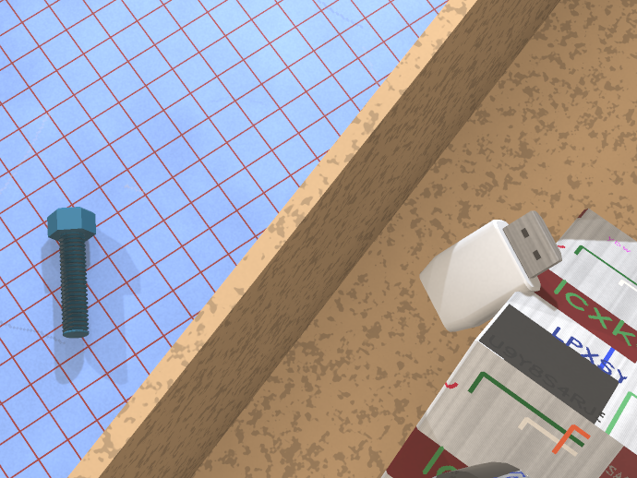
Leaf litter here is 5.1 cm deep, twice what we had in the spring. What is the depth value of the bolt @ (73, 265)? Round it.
47 cm.

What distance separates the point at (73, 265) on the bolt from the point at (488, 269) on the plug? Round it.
14 cm.

